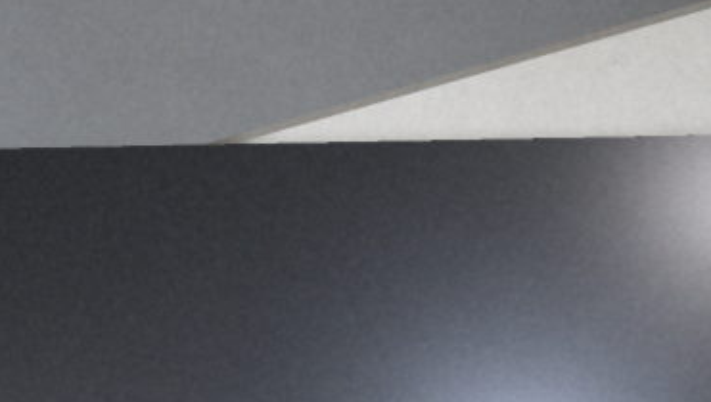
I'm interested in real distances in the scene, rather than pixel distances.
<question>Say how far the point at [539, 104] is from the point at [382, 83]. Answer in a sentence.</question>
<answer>The straight-line distance between the point at [539, 104] and the point at [382, 83] is 881 millimeters.</answer>
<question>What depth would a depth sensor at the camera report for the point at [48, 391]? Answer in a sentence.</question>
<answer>The camera sees the point at [48, 391] at a depth of 294 millimeters.</answer>
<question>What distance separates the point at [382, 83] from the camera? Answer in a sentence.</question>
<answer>Measured from the camera, the point at [382, 83] is 1146 millimeters away.</answer>
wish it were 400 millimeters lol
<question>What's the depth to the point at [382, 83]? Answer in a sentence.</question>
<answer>Measured from the camera, the point at [382, 83] is 1146 millimeters away.</answer>
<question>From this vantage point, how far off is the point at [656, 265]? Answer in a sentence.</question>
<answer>The point at [656, 265] has a depth from the camera of 268 millimeters.</answer>
